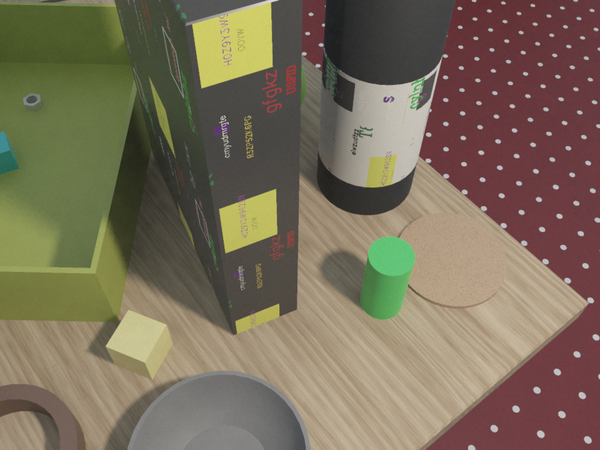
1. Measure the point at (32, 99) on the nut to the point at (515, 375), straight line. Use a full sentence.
Between the point at (32, 99) on the nut and the point at (515, 375), the distance is 0.937 m.
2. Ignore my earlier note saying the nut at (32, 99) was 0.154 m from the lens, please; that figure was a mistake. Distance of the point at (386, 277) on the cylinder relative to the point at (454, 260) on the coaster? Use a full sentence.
The vector from the point at (454, 260) on the coaster to the point at (386, 277) on the cylinder has a length of 0.106 m.
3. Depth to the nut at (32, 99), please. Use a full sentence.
The depth at the nut at (32, 99) is 0.665 m.
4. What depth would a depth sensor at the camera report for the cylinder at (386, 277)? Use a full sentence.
The distance from the camera to the cylinder at (386, 277) is 0.485 m.
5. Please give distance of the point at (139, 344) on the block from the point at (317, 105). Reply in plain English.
Straight-line distance, the point at (139, 344) on the block to the point at (317, 105): 0.309 m.
